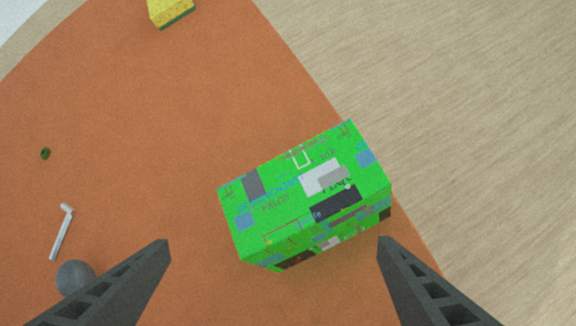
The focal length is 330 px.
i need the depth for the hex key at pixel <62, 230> 306 millimeters
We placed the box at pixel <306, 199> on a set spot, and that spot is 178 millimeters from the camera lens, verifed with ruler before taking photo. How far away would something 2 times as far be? 356 millimeters
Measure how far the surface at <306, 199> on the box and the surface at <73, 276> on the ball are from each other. 226 millimeters
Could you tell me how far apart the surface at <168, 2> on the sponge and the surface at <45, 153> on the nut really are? 268 millimeters
